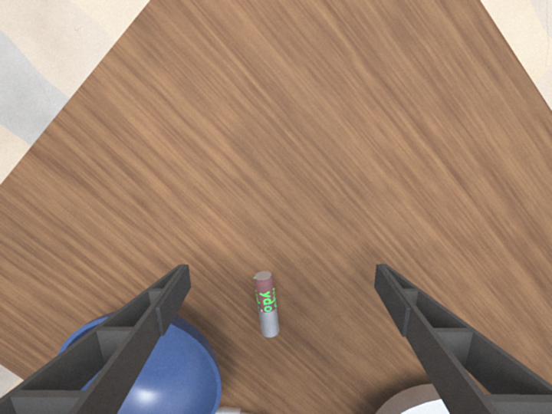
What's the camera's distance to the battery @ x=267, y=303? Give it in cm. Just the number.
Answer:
20.1
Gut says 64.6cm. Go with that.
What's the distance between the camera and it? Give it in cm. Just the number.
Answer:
20.1
